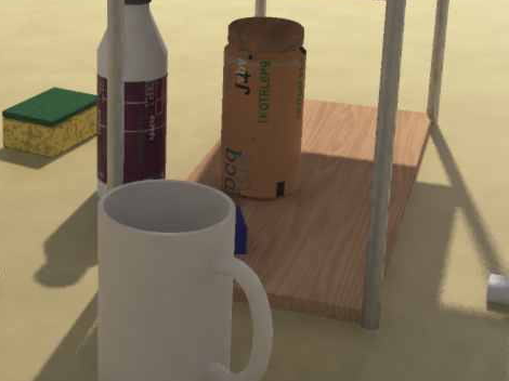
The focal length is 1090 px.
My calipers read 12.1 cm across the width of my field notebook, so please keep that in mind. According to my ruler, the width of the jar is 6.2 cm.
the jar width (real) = 6.2 cm.
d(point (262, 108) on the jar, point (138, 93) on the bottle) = 9.7 cm.
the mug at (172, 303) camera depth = 57.9 cm.
